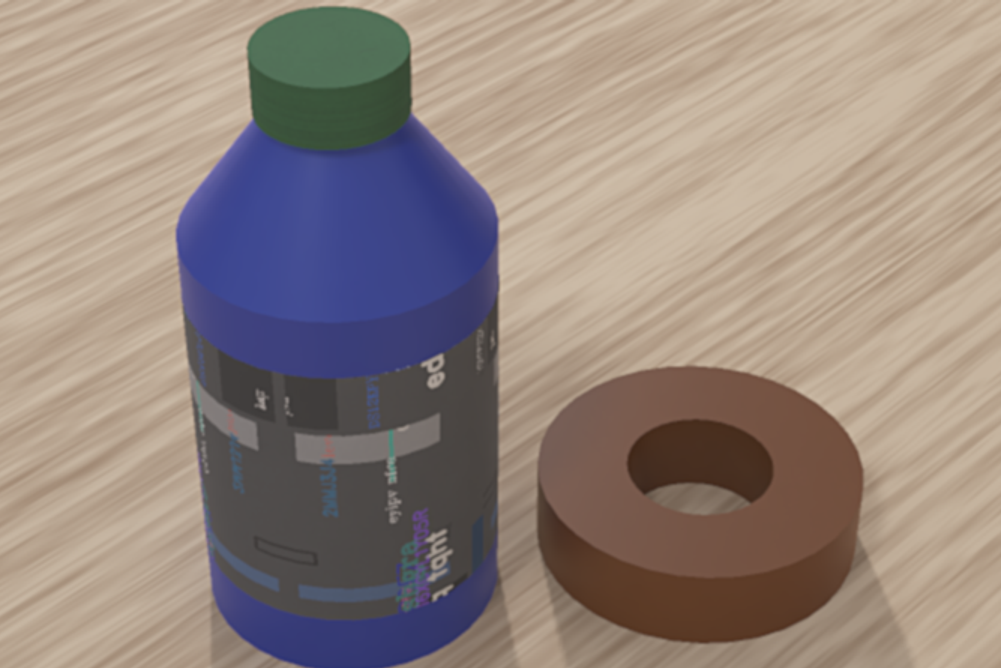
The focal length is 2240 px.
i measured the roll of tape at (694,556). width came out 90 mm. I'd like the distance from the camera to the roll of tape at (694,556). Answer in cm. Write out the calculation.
Physical span: about 9.0 cm, as given
Endpoints: (538, 500), (860, 509)
Span in the image = sqrt((860 - 538)^2 + (509 - 500)^2) = 322 px
Depth = focal length * physical span / span in the image = 2240 * 9.0 / 322 = 62.6 cm
